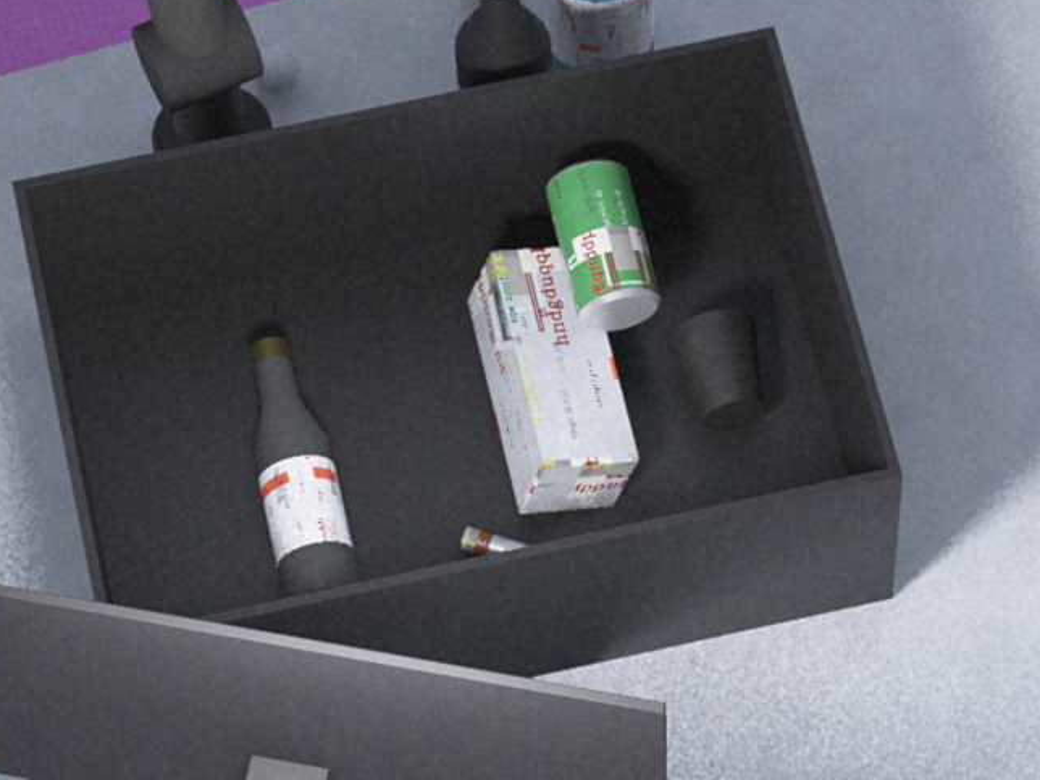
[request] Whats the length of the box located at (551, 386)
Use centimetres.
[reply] That's around 21 cm.
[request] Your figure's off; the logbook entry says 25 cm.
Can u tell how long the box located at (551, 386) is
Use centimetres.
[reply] 25 cm end to end.
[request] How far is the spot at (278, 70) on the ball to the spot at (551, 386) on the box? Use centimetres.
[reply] I get 47 cm.
